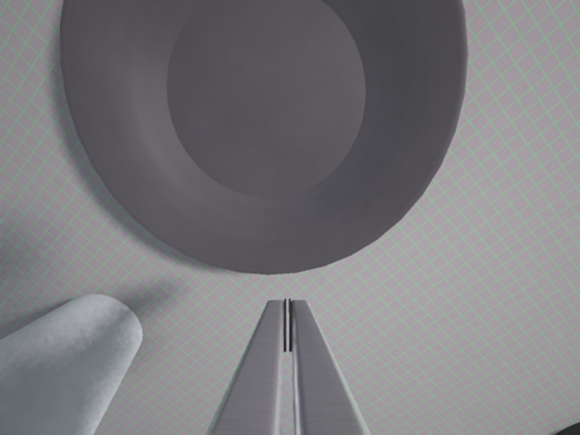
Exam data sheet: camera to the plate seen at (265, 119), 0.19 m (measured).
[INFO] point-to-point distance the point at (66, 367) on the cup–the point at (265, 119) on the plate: 0.2 m
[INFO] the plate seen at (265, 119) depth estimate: 0.19 m
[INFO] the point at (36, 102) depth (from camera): 0.2 m
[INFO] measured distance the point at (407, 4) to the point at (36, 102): 0.25 m
